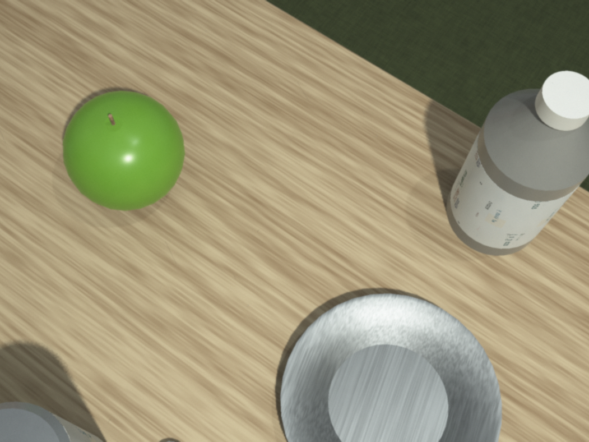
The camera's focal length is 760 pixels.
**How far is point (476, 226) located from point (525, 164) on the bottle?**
0.09 m

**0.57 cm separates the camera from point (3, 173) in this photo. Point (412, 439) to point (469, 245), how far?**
0.144 m

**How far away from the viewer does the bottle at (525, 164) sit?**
0.441 m

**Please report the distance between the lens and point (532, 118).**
0.431 m

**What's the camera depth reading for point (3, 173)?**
That 0.57 cm doesn't fit this picture. I'd estimate 0.569 m.

